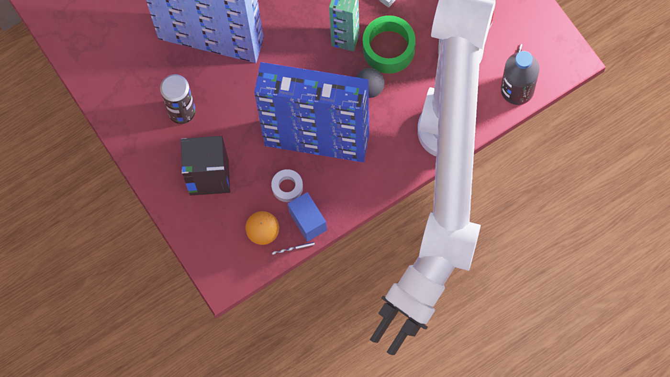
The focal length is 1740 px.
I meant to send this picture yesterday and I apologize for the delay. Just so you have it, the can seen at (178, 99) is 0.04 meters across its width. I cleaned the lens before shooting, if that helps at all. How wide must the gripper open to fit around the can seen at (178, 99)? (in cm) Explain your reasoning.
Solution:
Actual size = 4.0 cm, as given
So the width is 4.0 cm.
